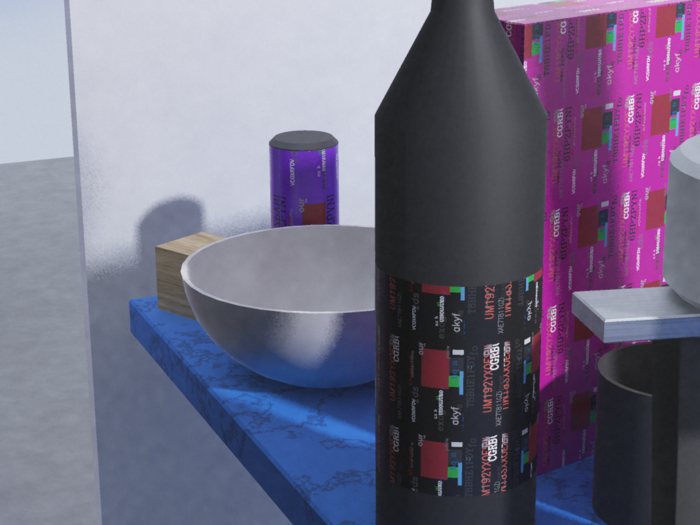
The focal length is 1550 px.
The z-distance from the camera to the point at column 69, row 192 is 195.3 inches.
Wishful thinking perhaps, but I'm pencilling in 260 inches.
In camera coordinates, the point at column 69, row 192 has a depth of 195.3 inches.
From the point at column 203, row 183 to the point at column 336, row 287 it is 9.1 inches.
